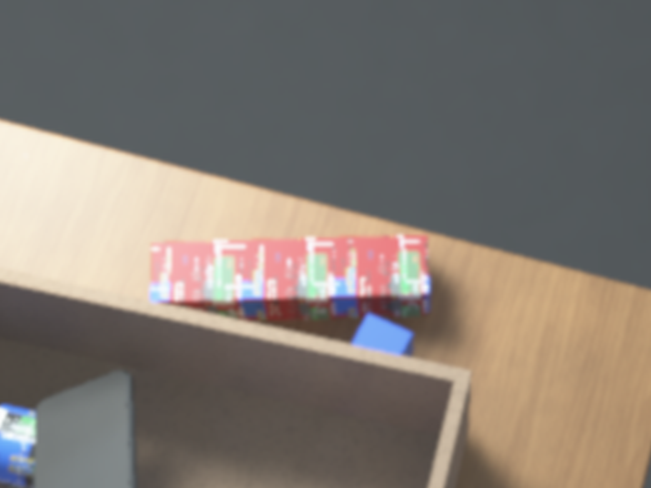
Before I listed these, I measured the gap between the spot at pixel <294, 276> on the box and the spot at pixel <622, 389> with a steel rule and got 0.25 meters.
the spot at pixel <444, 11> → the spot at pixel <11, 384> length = 1.15 meters
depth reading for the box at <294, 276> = 1.39 meters
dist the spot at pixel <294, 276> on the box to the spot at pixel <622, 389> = 0.25 meters
